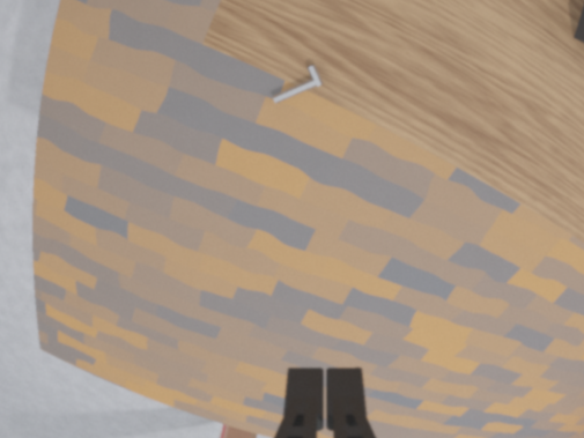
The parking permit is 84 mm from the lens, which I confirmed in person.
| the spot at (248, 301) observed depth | 496 mm |
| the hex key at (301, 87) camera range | 350 mm |
